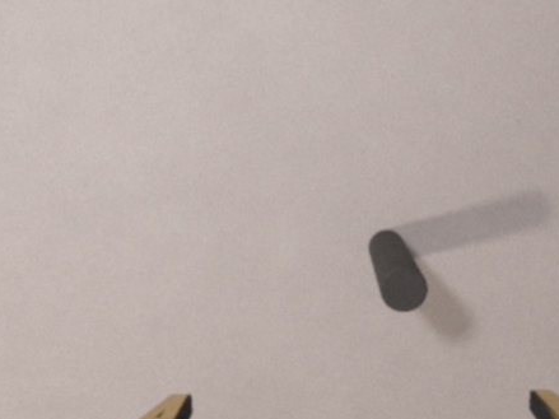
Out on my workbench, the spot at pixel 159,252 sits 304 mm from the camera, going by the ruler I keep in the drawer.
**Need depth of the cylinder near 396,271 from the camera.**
220 mm

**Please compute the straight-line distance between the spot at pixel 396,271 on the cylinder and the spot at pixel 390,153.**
84 mm

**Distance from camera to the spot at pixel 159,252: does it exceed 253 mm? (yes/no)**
Yes

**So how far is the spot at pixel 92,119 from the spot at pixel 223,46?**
79 mm

